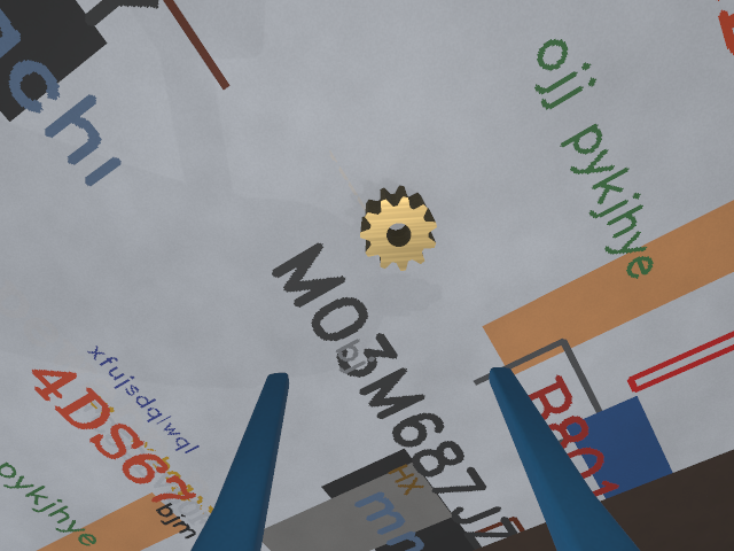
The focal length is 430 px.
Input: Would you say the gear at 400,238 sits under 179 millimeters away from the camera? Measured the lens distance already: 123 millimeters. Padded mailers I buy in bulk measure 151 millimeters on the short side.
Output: yes
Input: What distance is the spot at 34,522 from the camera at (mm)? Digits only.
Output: 180
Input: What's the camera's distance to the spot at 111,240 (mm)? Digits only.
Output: 135
